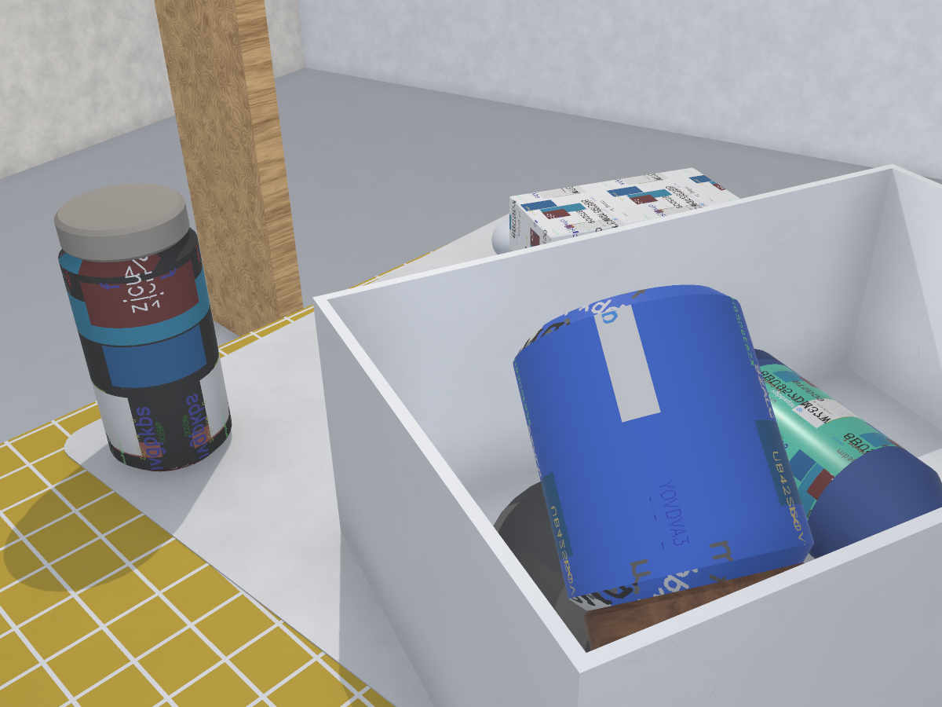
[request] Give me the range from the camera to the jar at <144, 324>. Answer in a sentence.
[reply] Along the camera's viewing axis, the jar at <144, 324> is 42cm out.
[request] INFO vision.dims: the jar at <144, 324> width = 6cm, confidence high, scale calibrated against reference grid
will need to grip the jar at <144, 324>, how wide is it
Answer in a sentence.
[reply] The jar at <144, 324> has a width of 6cm.
